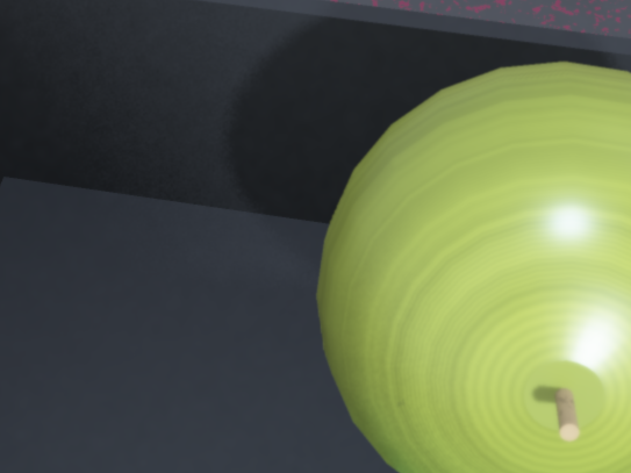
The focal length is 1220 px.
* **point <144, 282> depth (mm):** 304
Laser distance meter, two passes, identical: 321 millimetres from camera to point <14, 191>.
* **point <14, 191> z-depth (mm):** 321
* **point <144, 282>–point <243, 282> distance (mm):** 25
